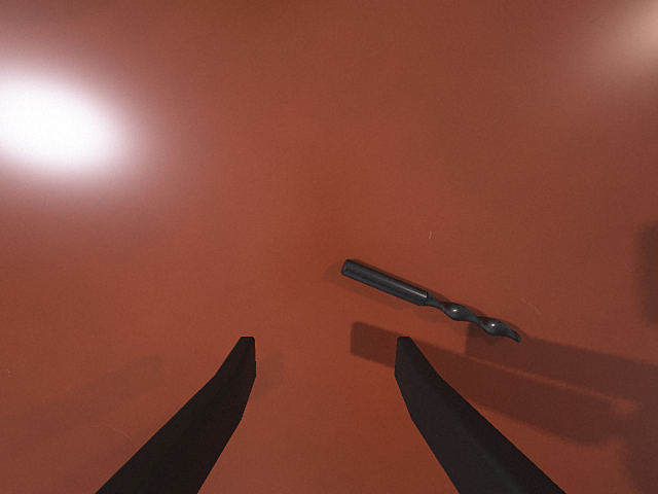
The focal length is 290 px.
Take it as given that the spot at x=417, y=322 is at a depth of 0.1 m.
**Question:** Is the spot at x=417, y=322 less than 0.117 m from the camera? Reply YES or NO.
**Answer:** YES

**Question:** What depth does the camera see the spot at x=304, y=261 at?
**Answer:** 0.096 m

